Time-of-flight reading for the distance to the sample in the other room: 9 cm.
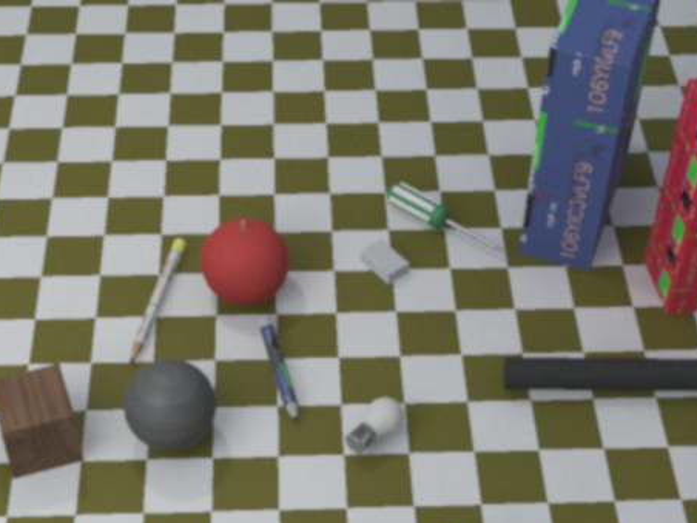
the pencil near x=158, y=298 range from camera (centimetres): 111.4
